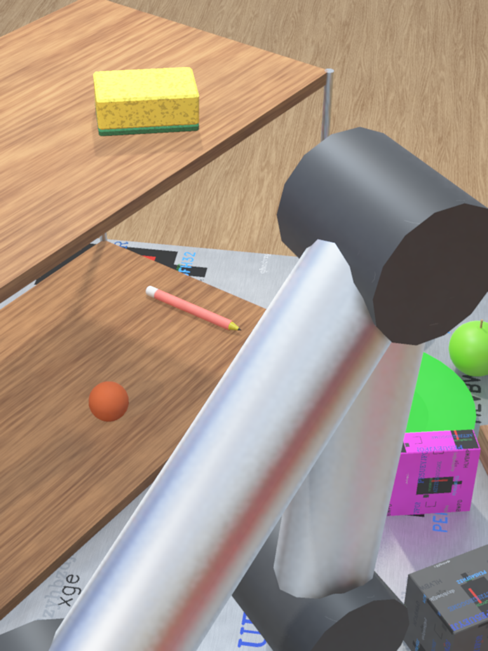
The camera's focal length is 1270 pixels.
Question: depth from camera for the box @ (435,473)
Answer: 1154 millimetres.

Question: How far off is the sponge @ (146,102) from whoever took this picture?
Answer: I'd say 1081 millimetres.

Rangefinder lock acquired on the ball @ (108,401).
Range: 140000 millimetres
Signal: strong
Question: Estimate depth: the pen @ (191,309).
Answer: Around 1400 millimetres.

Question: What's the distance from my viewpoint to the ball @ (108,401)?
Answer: It looks closer to 1236 millimetres, so I'd double-check that 140000 millimetres.

